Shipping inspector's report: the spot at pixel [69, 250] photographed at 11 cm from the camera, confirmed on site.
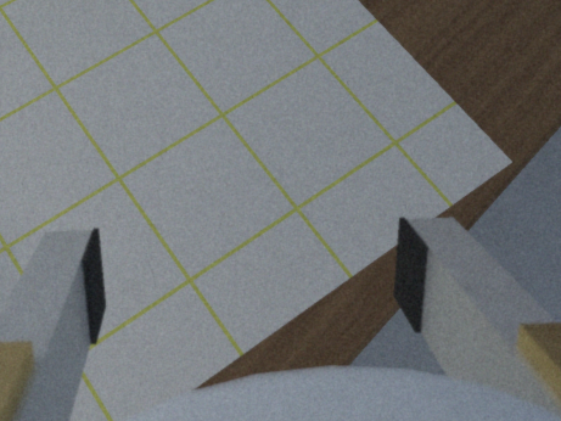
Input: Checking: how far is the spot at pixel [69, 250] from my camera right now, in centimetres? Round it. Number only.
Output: 11
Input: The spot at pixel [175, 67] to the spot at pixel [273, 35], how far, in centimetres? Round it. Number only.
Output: 3
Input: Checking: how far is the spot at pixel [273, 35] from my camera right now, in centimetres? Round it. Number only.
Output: 22
